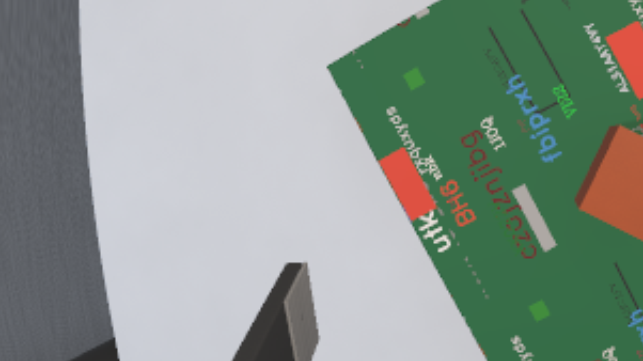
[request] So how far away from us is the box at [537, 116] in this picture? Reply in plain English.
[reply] About 11.2 inches.
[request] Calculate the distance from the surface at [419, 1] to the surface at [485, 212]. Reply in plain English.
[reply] I get 4.5 inches.
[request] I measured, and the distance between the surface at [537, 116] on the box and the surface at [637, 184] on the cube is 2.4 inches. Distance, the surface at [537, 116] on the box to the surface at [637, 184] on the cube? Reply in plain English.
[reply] I'll go with the given 2.4 inches.
